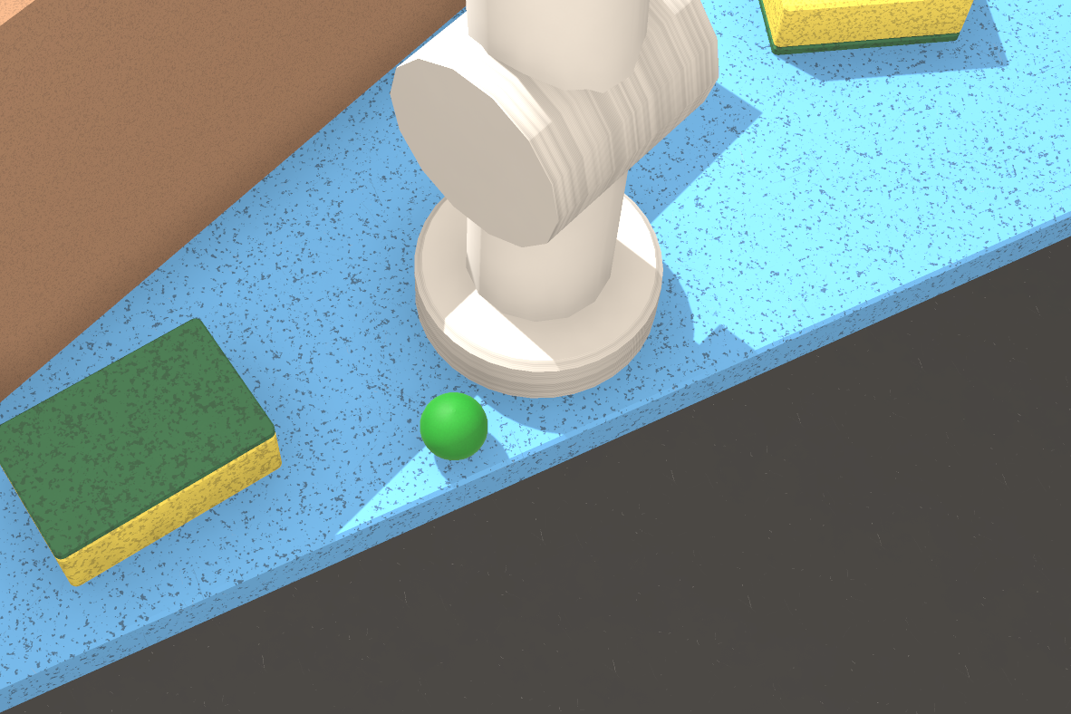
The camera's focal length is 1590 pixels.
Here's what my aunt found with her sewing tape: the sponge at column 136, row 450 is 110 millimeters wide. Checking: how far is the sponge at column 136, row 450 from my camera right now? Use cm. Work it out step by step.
Real size ≈ 11.0 cm (your figure)
Edges: (28, 511), (244, 384)
Size in pixels = √((244 - 28)² + (511 - 384)²) = 251 px
Distance from the camera = focal length · real size / size in pixels = 1590 · 11.0 / 251 = 69.7 cm
